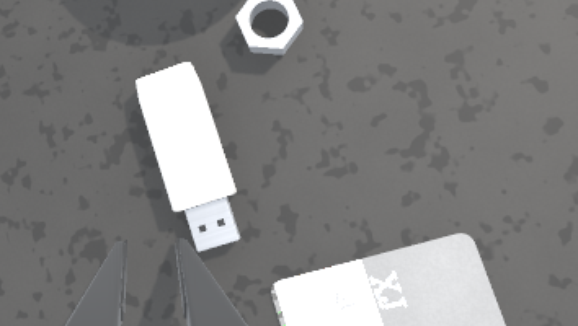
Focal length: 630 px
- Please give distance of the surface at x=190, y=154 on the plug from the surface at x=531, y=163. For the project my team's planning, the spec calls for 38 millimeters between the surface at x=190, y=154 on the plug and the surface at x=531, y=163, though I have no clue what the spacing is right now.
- ~88 millimeters
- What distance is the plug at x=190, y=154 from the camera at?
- Depth: 170 millimeters.
